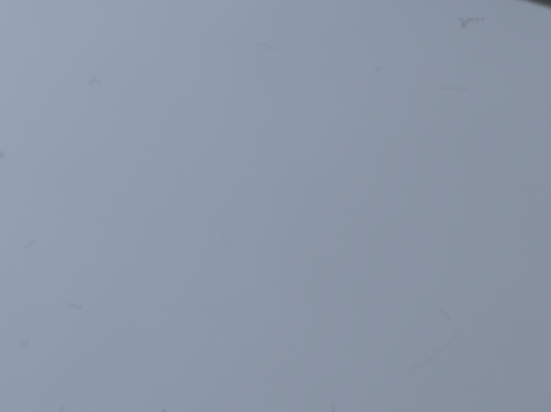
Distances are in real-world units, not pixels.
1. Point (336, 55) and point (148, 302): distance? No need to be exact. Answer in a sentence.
Measured point to point, point (336, 55) and point (148, 302) are 10 centimeters apart.
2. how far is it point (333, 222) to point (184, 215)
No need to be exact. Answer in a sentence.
Point (333, 222) and point (184, 215) are 5 centimeters apart.
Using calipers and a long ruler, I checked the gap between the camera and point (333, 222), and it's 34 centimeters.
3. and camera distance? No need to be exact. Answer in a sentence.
Measured from the camera, point (333, 222) is 34 centimeters away.
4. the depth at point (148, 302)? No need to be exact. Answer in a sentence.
Seen from the camera, point (148, 302) lies at a depth of 34 centimeters.
